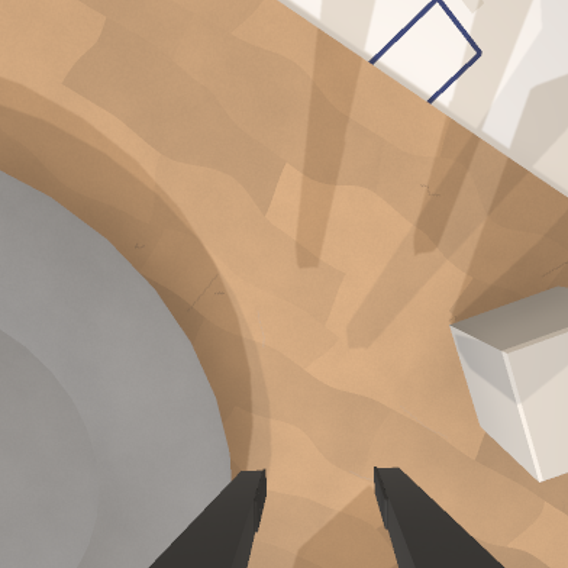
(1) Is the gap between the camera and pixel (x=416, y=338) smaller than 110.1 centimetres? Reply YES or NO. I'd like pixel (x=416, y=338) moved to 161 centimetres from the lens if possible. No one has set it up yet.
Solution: YES
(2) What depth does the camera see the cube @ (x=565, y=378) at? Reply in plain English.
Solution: The range from the camera to the cube @ (x=565, y=378) is 11.8 centimetres.
